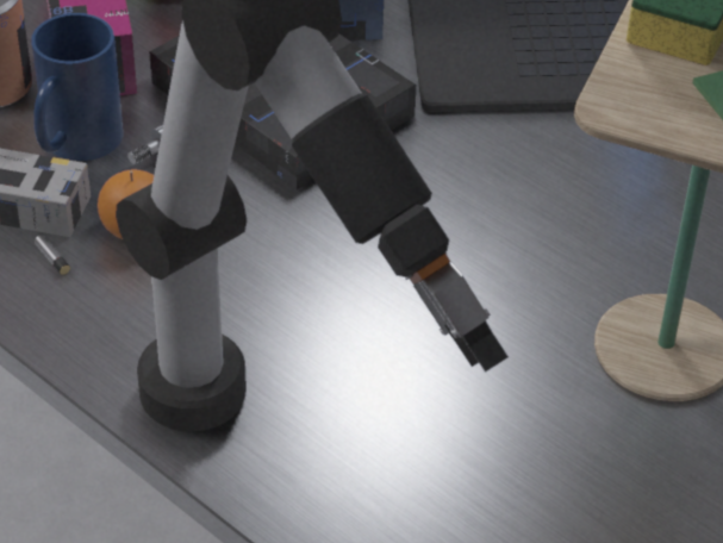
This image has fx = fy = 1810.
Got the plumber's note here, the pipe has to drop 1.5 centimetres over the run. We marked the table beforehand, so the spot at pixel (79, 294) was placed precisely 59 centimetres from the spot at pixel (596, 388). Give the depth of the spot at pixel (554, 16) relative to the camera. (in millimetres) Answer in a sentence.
It's 2413 millimetres away.
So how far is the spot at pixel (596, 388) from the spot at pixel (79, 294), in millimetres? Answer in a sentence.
It comes to 590 millimetres.
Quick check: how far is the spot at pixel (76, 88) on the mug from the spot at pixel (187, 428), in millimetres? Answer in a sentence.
It comes to 470 millimetres.
